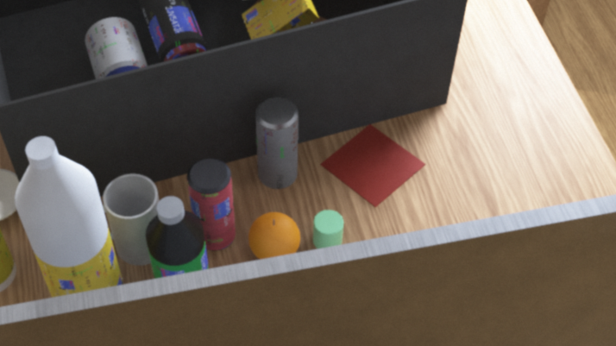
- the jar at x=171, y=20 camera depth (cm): 133.6
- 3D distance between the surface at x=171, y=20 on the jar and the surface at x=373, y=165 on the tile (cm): 34.8
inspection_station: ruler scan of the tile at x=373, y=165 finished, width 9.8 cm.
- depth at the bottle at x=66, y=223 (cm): 97.6
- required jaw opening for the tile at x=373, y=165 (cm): 9.8
